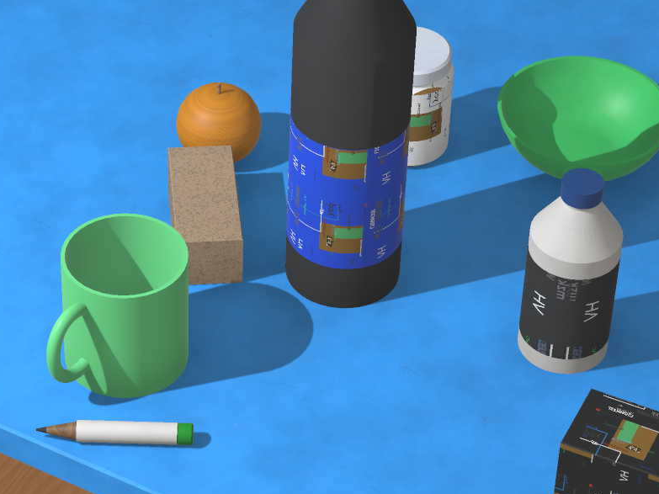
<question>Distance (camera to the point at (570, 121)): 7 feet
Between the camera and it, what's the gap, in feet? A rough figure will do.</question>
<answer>7 feet</answer>
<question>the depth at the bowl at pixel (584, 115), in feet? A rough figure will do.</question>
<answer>7 feet</answer>
